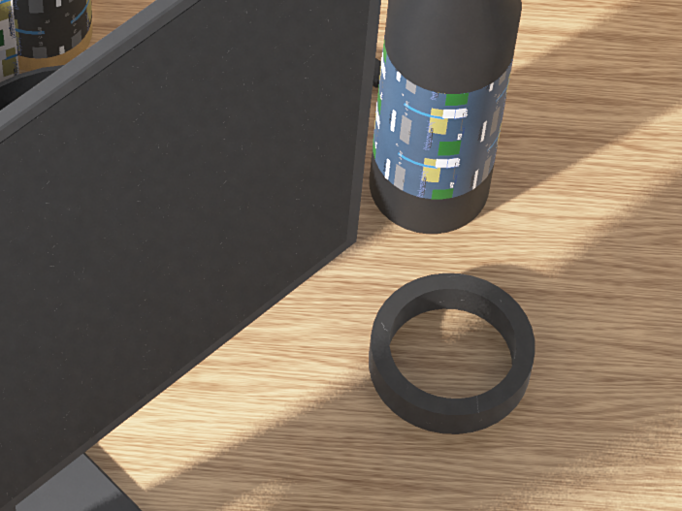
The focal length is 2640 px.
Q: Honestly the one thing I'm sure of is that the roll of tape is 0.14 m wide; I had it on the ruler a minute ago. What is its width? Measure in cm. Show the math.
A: Actual size = 14.0 cm (as stated)
There's nothing to calculate: the width is 14.0 cm.
